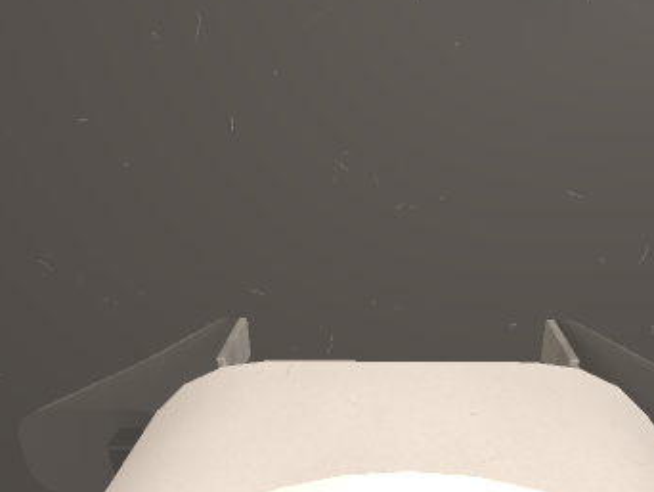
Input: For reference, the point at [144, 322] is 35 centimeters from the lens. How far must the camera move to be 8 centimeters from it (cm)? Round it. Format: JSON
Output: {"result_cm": 27}
